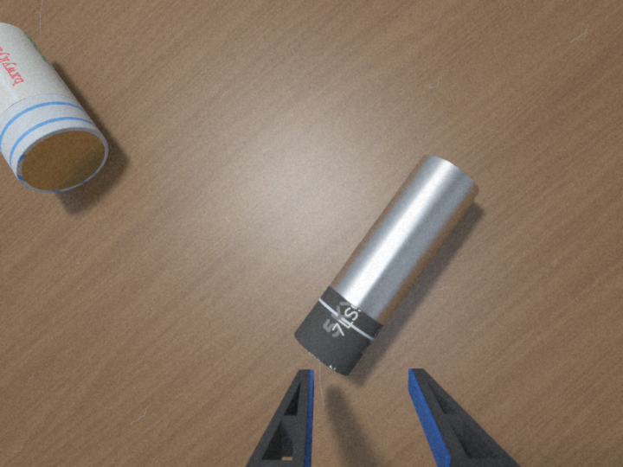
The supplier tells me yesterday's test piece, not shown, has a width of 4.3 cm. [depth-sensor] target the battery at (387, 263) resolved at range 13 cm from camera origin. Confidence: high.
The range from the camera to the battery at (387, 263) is 13 cm.
